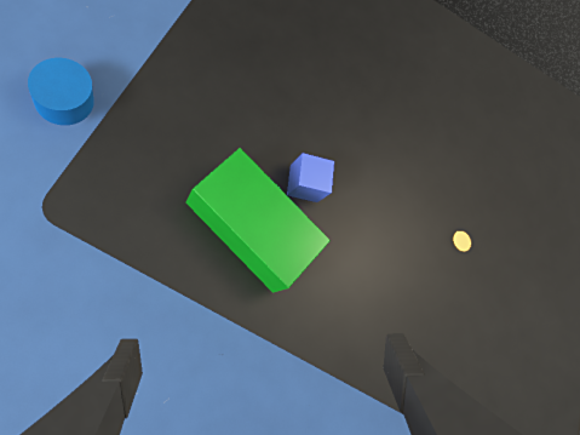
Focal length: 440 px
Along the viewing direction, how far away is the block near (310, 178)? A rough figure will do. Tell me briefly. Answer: The distance between the lens and the block near (310, 178) is 38 cm.
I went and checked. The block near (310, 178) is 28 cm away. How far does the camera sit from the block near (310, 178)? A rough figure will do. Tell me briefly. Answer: Measured from the camera, the block near (310, 178) is 28 cm away.
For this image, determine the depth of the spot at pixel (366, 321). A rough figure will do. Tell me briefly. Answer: The spot at pixel (366, 321) is at a depth of 29 cm.
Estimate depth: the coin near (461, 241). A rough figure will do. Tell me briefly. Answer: The camera sees the coin near (461, 241) at a depth of 34 cm.
